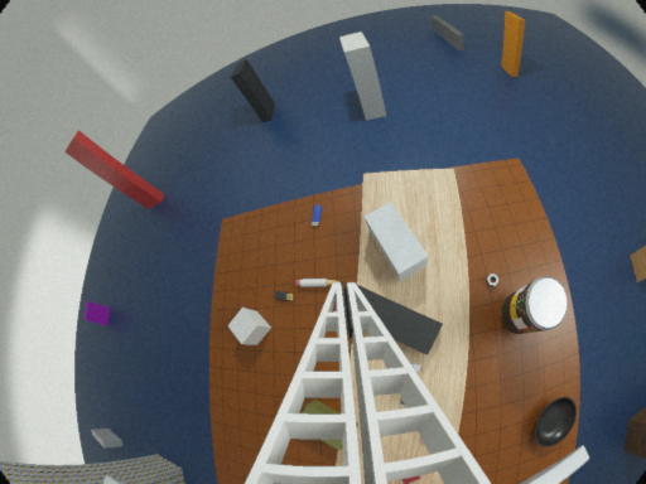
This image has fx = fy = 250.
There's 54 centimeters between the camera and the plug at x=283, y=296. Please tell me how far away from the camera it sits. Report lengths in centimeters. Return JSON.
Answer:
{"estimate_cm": 54}
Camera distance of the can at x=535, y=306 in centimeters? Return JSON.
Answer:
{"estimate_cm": 26}
